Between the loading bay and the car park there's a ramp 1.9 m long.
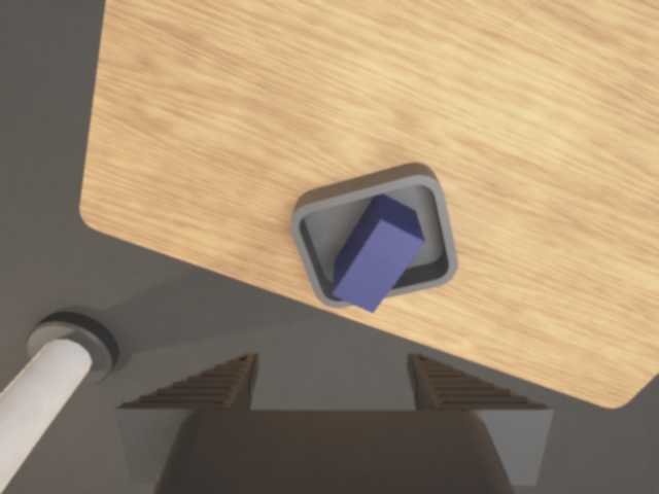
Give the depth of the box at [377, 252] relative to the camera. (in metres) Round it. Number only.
0.34
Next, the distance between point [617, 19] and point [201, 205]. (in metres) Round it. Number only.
0.35
